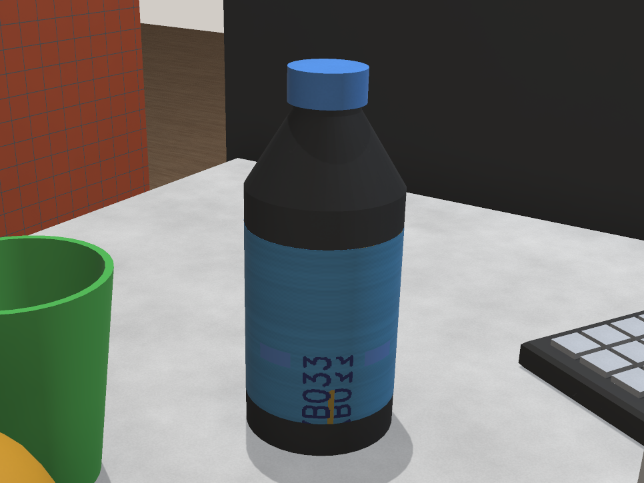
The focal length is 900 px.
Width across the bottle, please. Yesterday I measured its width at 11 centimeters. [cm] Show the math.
Actual size = 11.0 cm (your figure)
So the width is 11.0 cm.
